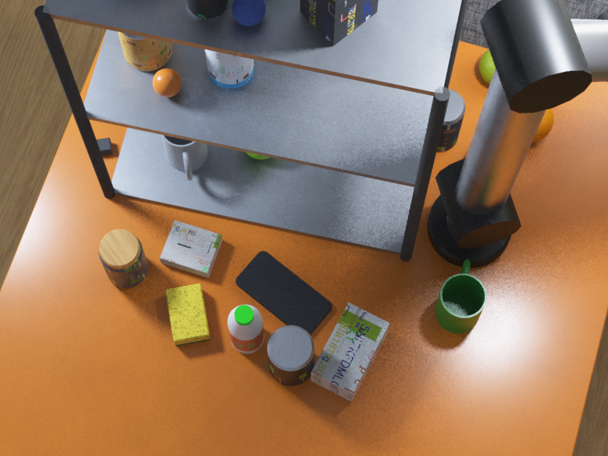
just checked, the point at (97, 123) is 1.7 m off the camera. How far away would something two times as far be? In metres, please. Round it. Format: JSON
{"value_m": 3.4}

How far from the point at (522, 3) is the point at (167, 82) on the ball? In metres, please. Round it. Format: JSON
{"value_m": 0.4}

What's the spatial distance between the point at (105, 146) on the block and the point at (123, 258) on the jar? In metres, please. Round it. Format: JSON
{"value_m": 0.2}

